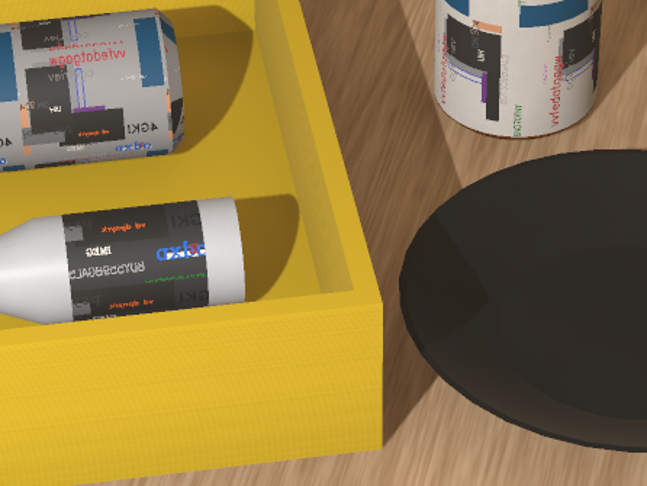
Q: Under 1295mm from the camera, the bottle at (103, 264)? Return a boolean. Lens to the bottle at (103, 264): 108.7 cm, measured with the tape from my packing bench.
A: true
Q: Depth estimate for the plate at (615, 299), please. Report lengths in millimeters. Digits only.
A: 1121
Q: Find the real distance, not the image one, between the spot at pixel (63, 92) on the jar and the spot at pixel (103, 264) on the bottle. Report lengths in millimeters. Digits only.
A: 102
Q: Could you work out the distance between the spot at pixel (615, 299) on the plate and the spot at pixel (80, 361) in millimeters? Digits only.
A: 242
